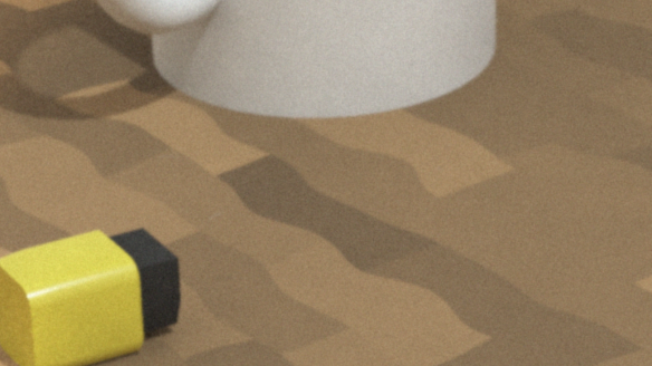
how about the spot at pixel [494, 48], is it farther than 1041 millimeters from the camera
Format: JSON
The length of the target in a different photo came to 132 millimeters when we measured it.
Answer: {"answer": false}
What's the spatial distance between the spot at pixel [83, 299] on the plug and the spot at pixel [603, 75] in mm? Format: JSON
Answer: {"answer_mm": 163}
